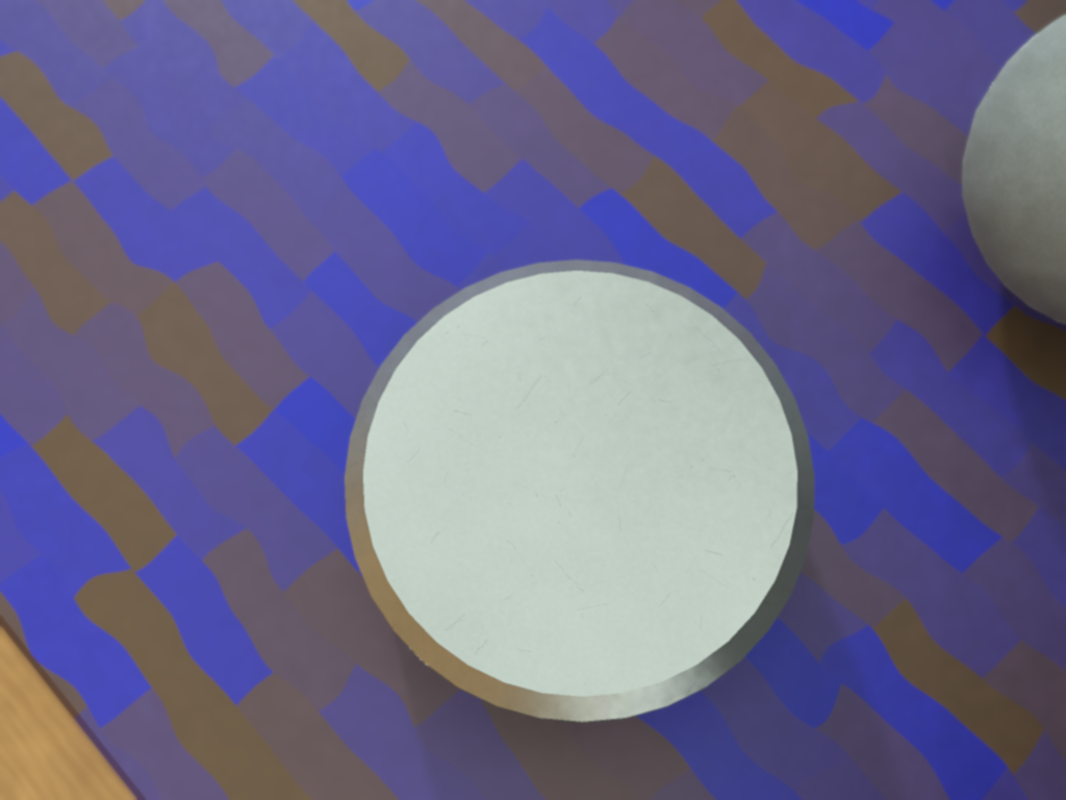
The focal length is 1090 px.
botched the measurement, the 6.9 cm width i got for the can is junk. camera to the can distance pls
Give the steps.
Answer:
Real size ≈ 8.4 cm
Endpoints: (345, 490), (813, 490)
Size in the image = 813 - 345 = 468 px
Depth = focal length × real size / size in the image = 1090 × 8.4 / 468 = 19.6 cm
